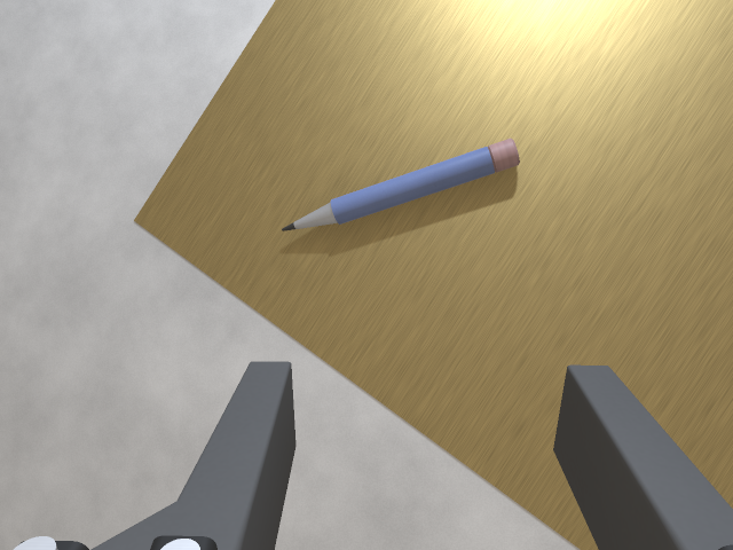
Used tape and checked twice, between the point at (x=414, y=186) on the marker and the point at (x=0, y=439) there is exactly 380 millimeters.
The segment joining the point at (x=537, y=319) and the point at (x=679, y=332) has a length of 80 millimeters.
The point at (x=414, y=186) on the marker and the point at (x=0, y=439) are 380 millimeters apart.
